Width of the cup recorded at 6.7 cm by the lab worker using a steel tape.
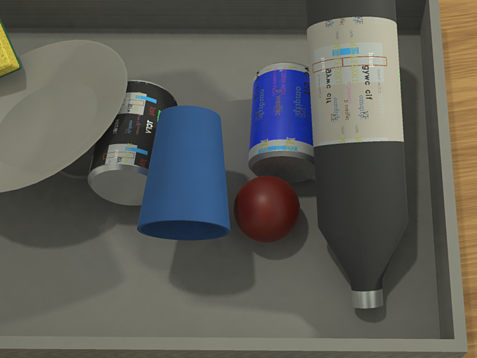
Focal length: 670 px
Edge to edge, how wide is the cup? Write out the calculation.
Real span = 6.7 cm, as given
There's nothing to calculate: the width is 6.7 cm.
